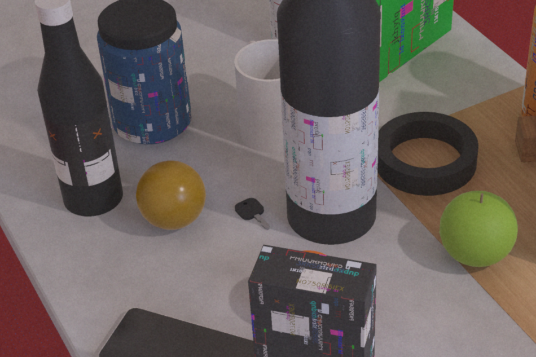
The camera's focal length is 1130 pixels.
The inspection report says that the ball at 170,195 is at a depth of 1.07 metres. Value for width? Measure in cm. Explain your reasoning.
Depth ≈ 107.0 cm (as stated)
Edges: (146, 219), (195, 171)
Size in pixels = √((195 - 146)² + (219 - 171)²) = 69 px
Physical size = depth · size in pixels / focal length = 107.0 · 69 / 1130 = 6.5 cm
